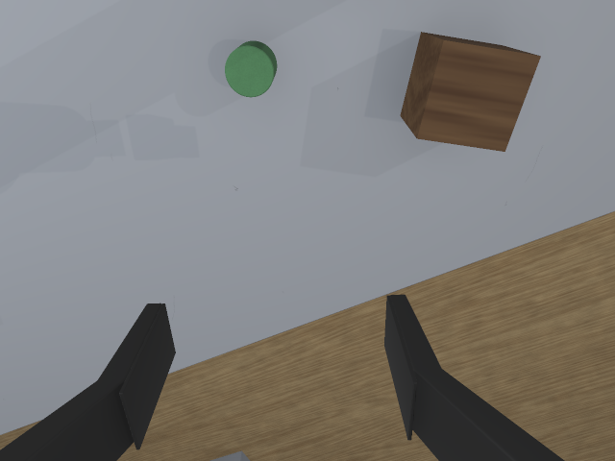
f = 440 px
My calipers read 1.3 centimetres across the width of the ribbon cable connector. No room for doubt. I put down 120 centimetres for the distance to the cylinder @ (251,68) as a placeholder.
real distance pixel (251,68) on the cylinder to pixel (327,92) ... 5 centimetres
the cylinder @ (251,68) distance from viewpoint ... 24 centimetres
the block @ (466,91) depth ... 22 centimetres
